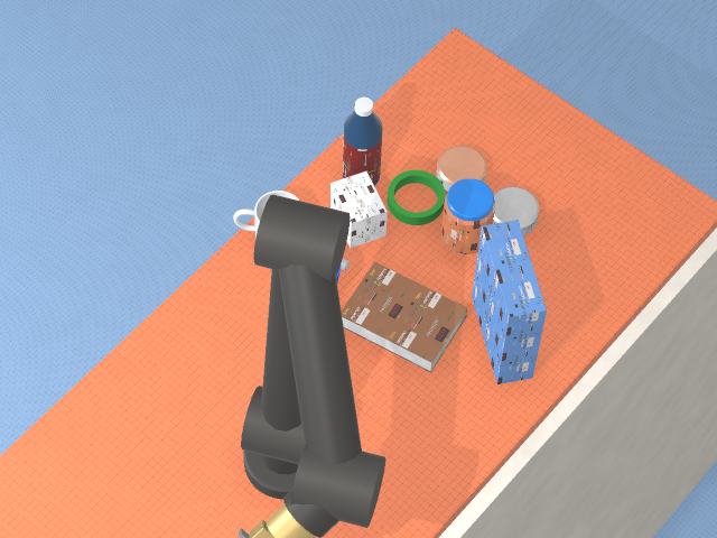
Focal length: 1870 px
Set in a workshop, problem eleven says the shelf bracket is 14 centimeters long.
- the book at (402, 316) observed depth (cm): 304
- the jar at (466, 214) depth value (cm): 305
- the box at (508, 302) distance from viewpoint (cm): 285
